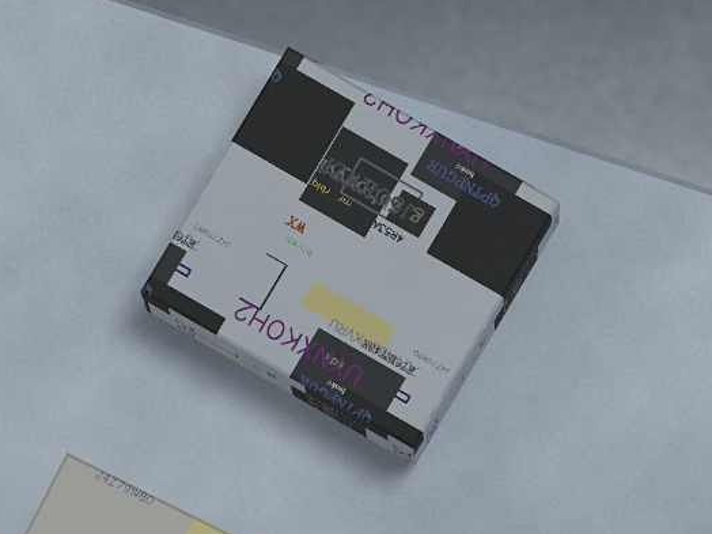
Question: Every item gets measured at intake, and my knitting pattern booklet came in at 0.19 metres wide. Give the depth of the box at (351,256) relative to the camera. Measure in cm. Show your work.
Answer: Real span ~ 8.1 cm
Edge pixels: (211, 174), (491, 336)
Apparent span = sqrt((491 - 211)**2 + (336 - 174)**2) = 323 px
Focal length ~ 5960 px
Depth = focal length * real span / apparent span = 5960 * 8.1 / 323 = 149.5 cm
